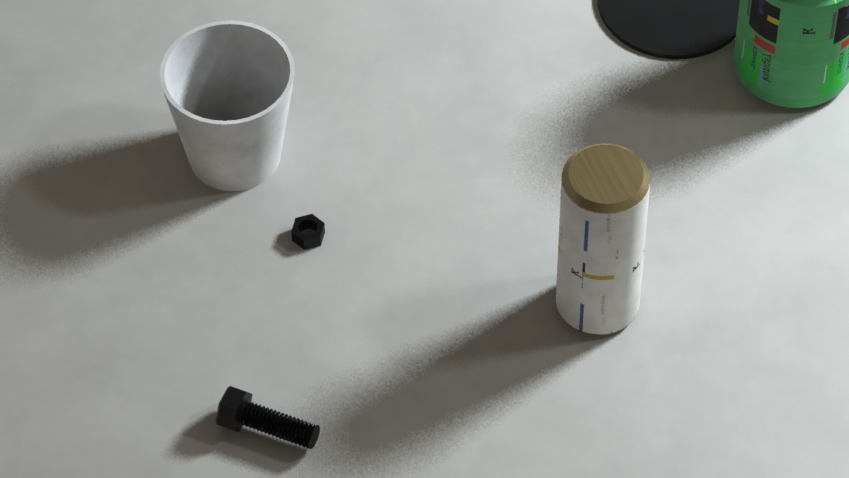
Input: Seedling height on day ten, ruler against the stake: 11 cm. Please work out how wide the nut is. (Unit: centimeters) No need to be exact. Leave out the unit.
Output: 2
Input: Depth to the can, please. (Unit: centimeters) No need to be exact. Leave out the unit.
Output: 182
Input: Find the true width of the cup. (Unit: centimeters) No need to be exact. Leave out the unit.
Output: 8
